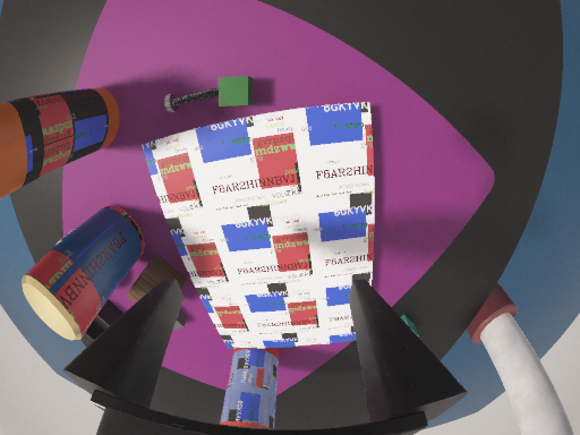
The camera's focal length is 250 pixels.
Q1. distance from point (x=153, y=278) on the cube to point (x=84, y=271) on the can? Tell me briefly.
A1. Going straight from point (x=153, y=278) on the cube to point (x=84, y=271) on the can covers 7.6 cm.

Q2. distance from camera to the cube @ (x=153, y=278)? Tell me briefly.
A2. The cube @ (x=153, y=278) has a depth from the camera of 20.5 cm.

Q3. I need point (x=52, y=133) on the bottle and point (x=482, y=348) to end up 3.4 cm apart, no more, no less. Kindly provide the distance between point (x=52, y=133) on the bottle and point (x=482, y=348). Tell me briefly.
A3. The direct distance between point (x=52, y=133) on the bottle and point (x=482, y=348) works out to 264.1 cm.

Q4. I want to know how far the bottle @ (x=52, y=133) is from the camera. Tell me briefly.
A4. Relative to the camera, the bottle @ (x=52, y=133) sits at a depth of 9.7 cm.

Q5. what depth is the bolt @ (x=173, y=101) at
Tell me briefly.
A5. Seen from the camera, the bolt @ (x=173, y=101) lies at a depth of 15.4 cm.

